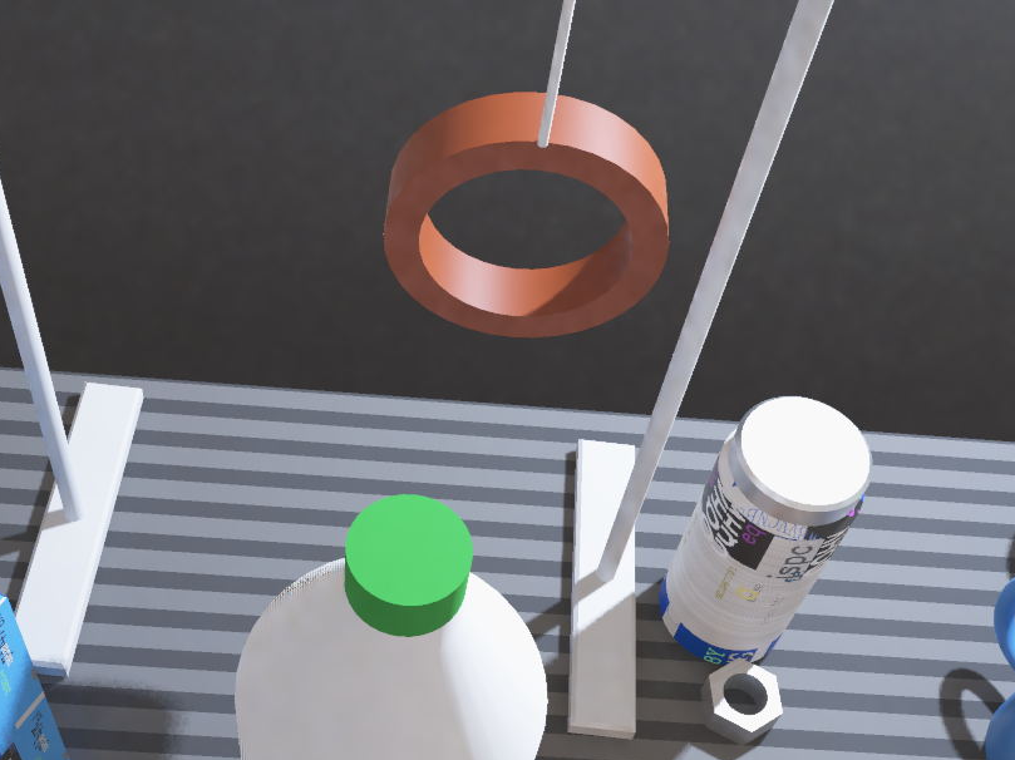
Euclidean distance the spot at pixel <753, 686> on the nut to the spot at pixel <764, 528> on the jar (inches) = 4.7
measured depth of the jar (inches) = 21.6
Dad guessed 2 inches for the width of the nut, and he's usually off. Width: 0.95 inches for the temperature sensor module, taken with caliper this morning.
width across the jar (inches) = 2.3
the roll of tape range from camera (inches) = 17.3
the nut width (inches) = 1.4
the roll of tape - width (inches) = 3.8
